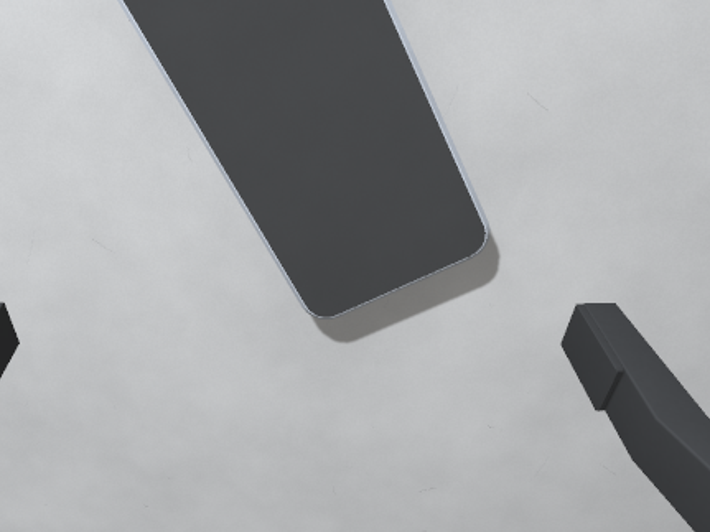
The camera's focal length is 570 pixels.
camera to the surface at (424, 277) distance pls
about 20.6 centimeters
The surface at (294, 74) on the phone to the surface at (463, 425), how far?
about 15.6 centimeters
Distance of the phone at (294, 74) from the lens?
about 17.6 centimeters
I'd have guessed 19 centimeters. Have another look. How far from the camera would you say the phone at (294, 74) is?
about 17.6 centimeters
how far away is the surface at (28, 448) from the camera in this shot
about 24.4 centimeters
